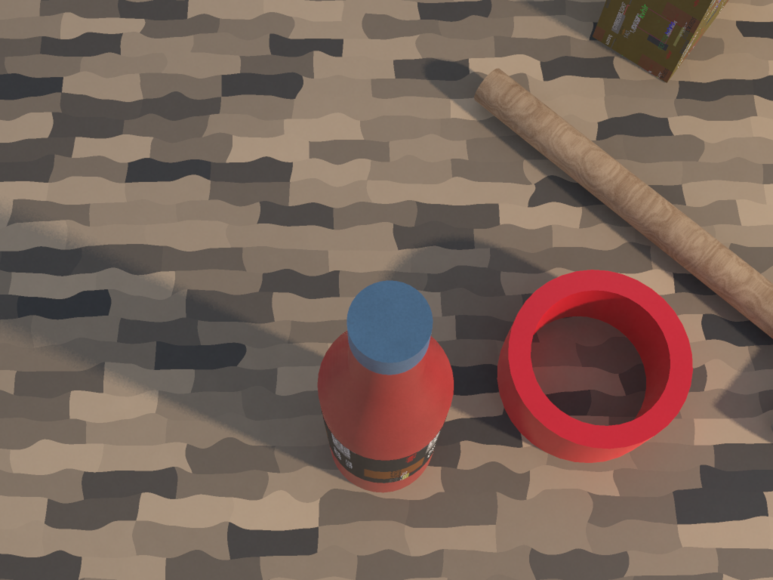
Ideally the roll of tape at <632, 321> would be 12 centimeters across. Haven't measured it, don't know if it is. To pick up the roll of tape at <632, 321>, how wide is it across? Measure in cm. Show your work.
Distance ≈ 53.7 cm
Endpoints: (513, 424), (670, 306)
Size in pixels = √((670 − 513)² + (424 − 306)²) = 196 px
Focal length ≈ 960 px
Actual size = distance × size in pixels ÷ focal length = 53.7 × 196 ÷ 960 = 11.0 cm
